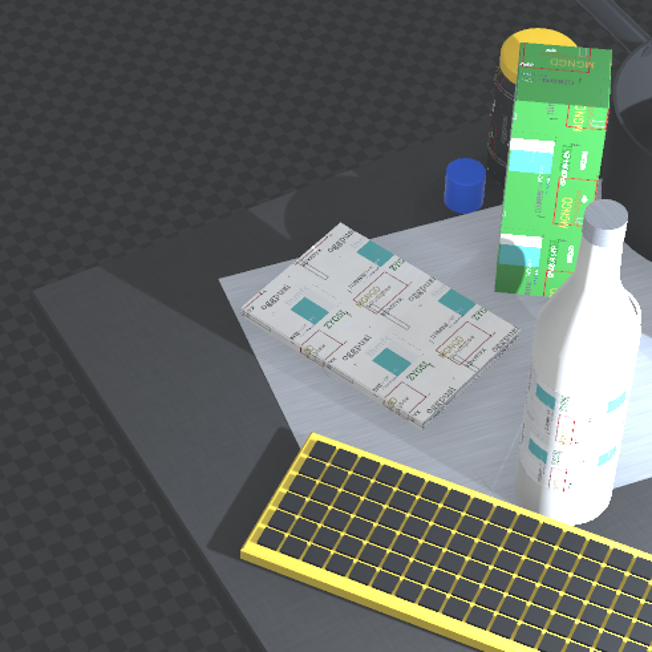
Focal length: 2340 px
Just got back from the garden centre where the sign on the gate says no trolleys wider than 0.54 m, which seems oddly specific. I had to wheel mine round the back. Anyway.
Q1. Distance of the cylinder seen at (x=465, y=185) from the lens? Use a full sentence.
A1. The distance from the camera to the cylinder seen at (x=465, y=185) is 2.02 m.

